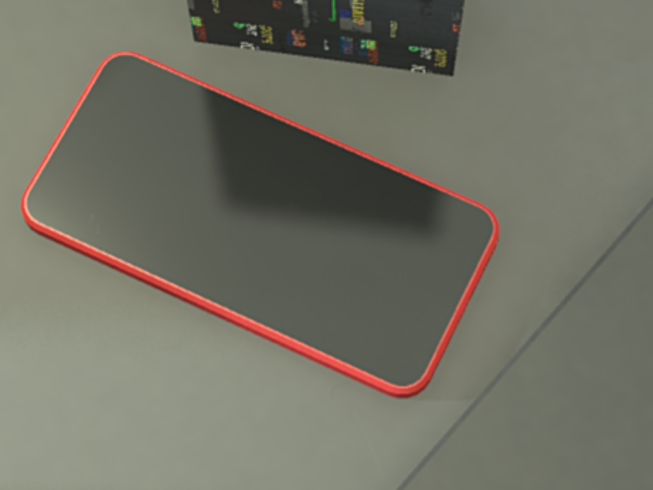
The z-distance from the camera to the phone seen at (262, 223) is 25 in.
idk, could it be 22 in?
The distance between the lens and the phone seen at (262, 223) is 25 in.
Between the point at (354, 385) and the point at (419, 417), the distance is 1 in.
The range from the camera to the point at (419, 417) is 24 in.
